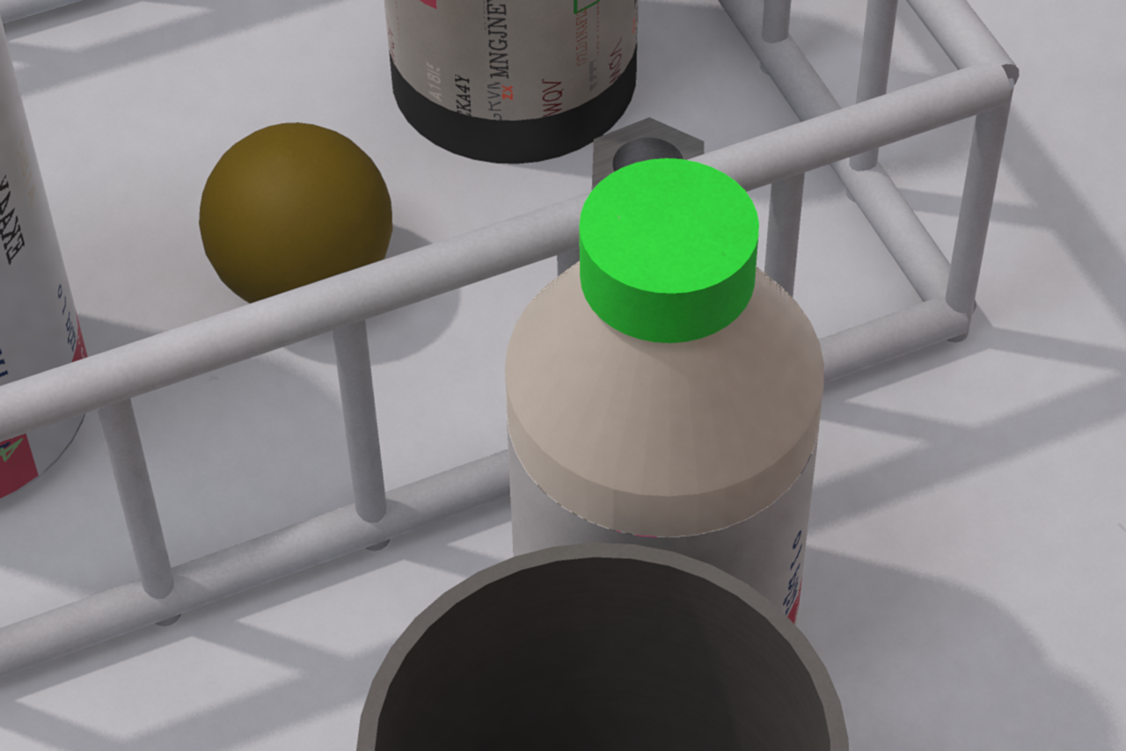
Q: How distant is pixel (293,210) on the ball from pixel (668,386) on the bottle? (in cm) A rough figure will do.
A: 14
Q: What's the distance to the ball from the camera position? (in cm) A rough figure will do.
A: 54
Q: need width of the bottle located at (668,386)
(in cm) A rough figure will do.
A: 6
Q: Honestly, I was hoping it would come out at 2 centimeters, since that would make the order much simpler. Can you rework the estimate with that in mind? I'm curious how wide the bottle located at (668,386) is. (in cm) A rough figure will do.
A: 6
